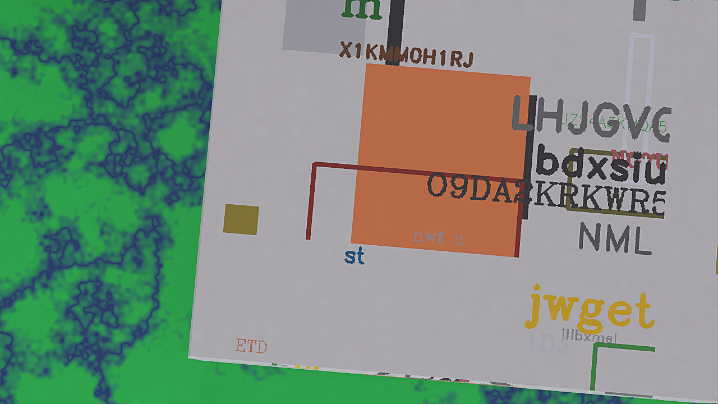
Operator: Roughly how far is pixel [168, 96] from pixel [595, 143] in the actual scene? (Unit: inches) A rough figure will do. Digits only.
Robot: 7
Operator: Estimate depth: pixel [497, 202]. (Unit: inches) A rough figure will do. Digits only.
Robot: 26
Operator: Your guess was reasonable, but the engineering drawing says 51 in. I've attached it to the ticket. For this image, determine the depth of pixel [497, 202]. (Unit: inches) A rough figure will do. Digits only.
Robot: 51
